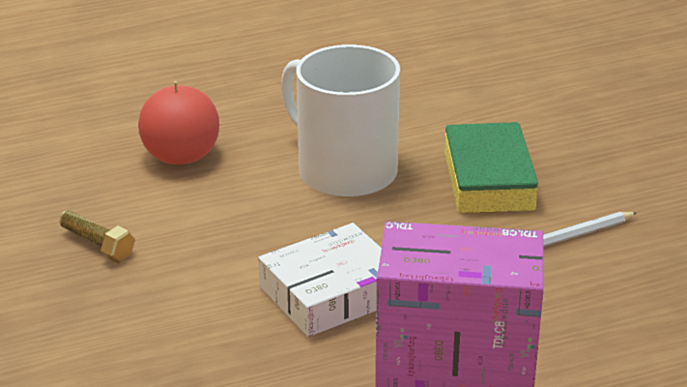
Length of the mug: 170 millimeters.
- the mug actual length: 170 millimeters
